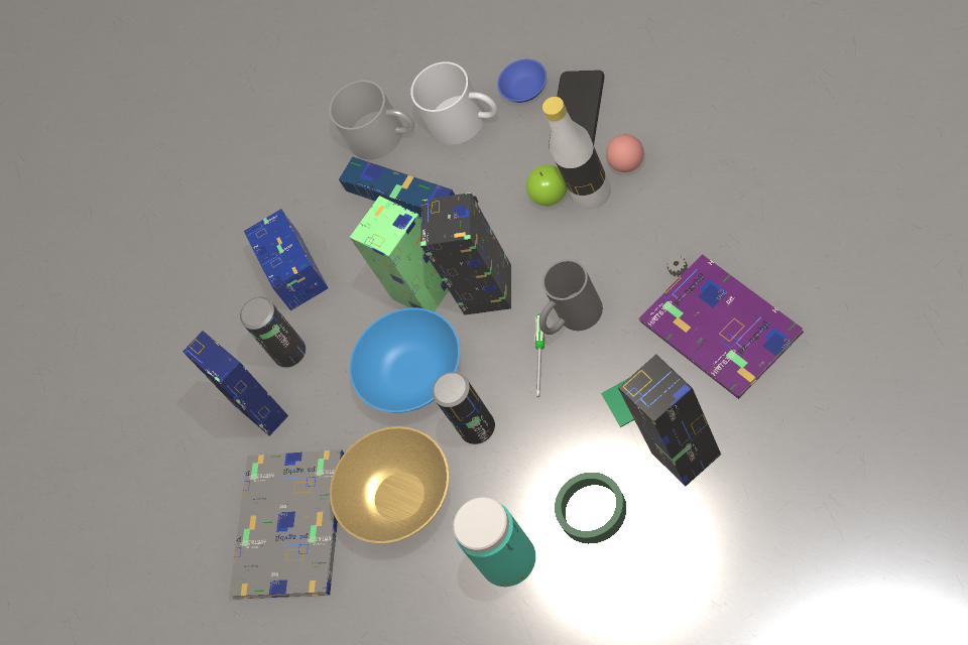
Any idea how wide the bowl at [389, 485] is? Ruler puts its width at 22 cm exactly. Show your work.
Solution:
Physical span ≈ 22.0 cm (as stated)
There's nothing to calculate: the width is 22.0 cm.
